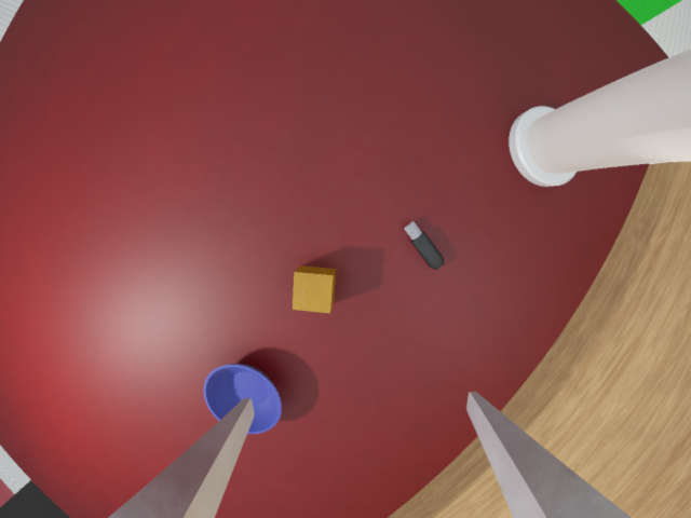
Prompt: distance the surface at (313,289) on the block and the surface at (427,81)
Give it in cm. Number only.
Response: 24.9

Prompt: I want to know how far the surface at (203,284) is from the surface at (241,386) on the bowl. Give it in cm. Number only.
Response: 13.2

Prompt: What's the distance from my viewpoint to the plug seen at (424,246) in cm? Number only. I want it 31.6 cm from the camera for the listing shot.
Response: 32.7

